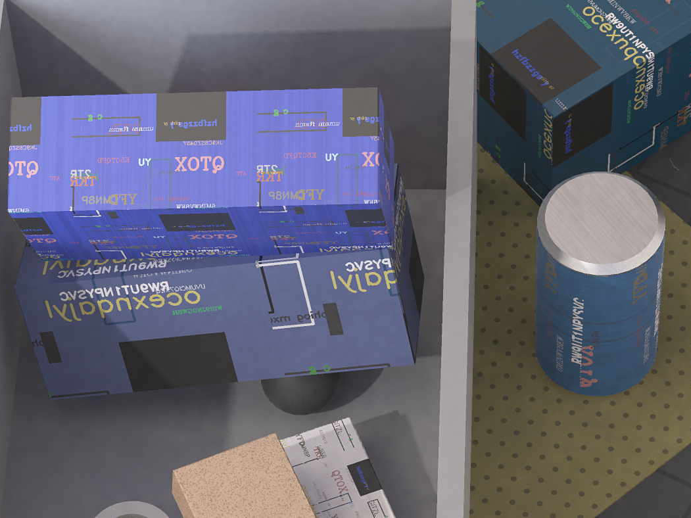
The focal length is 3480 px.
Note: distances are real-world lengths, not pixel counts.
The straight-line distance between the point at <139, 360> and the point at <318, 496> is 0.4 ft.
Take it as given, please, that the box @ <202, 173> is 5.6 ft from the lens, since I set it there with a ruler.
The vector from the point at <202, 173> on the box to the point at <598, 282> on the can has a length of 0.7 ft.
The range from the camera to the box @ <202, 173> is 5.6 ft.
